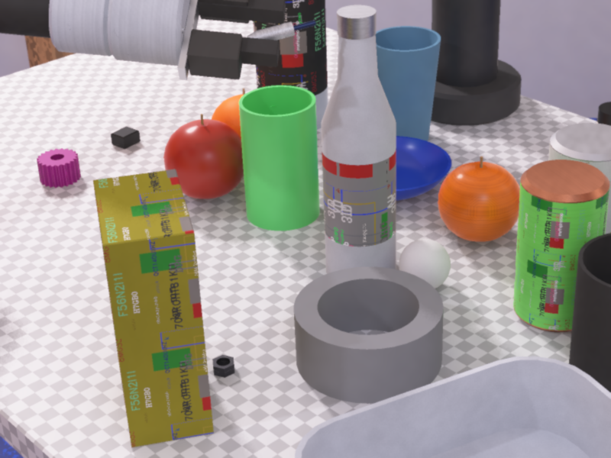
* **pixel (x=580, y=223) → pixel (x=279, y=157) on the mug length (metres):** 0.289
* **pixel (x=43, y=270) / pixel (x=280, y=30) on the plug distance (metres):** 0.322
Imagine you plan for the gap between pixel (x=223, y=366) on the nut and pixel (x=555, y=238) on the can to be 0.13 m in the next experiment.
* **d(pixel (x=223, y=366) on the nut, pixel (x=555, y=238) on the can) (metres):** 0.266
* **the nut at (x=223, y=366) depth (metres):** 0.895
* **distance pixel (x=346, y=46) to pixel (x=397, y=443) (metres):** 0.31
